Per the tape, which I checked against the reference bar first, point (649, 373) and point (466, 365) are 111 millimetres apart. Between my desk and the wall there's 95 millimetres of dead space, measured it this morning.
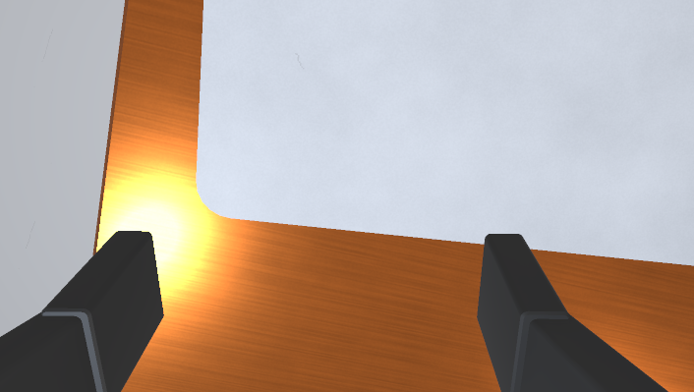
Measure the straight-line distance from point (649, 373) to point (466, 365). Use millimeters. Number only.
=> 111
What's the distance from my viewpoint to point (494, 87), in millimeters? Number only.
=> 269
